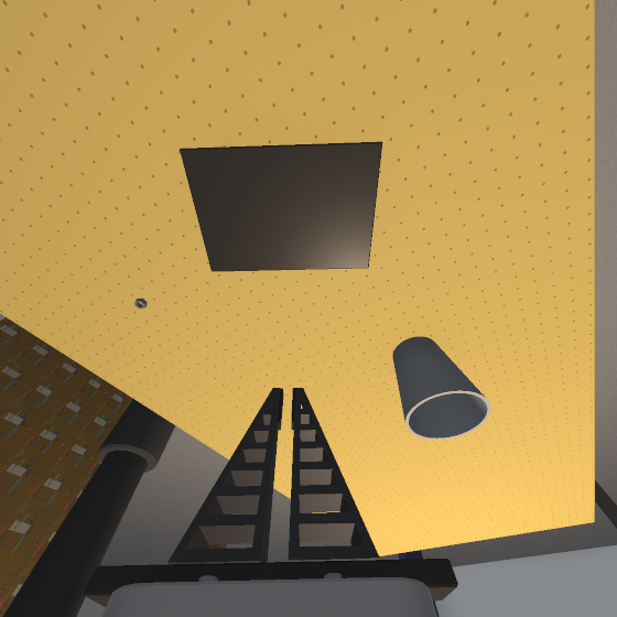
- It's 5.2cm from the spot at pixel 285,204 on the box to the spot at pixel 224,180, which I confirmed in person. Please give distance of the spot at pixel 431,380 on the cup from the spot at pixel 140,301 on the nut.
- around 39cm
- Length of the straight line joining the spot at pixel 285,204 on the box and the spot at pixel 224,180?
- 5.2cm
